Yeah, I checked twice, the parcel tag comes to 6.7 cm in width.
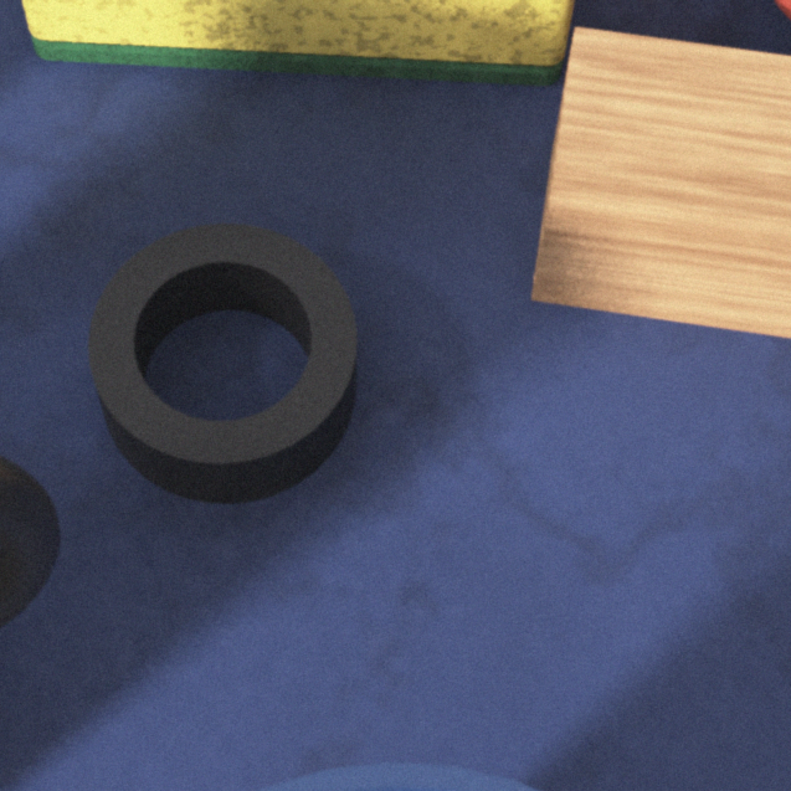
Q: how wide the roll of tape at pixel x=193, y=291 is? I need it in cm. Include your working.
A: Depth ≈ 33.5 cm
Edge pixels: (90, 363), (355, 363)
Size in pixels = 355 - 90 = 265 px
Focal length ≈ 1870 px
Actual size = depth × size in pixels / focal length = 33.5 × 265 / 1870 = 4.7 cm
